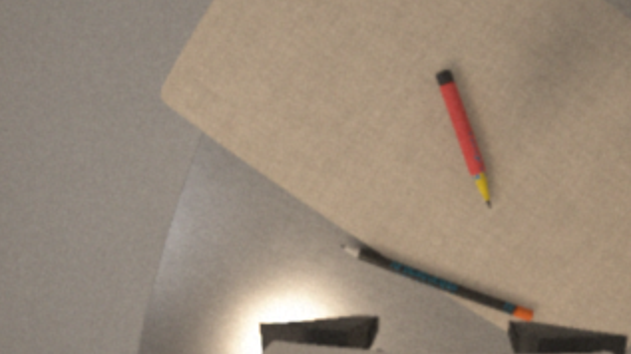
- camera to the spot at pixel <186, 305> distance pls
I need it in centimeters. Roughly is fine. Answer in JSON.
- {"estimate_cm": 32}
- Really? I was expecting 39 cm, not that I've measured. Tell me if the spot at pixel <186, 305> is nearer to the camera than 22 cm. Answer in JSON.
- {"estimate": false}
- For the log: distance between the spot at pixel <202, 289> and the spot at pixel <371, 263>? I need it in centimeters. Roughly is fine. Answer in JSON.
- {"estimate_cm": 13}
